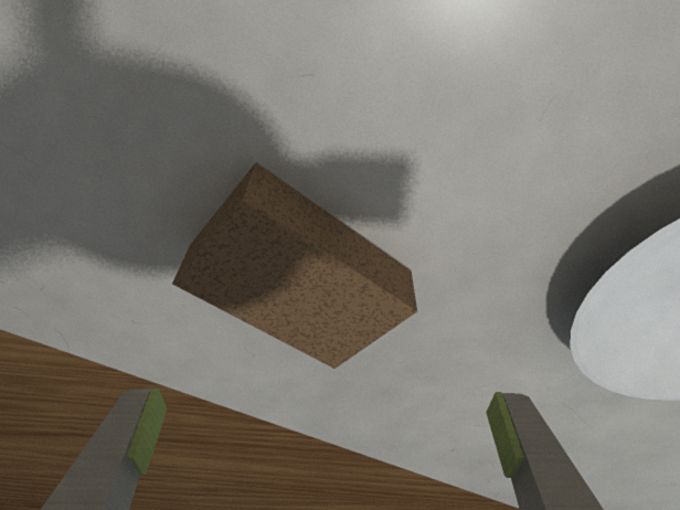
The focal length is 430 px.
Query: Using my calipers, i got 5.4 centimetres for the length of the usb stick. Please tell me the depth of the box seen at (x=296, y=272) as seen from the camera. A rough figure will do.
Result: Approximately 17 centimetres.
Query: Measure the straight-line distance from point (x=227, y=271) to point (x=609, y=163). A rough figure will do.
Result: Approximately 16 centimetres.
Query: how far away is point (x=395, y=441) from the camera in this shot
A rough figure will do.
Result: Approximately 32 centimetres.
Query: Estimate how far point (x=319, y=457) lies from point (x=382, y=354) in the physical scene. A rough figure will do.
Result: Approximately 14 centimetres.
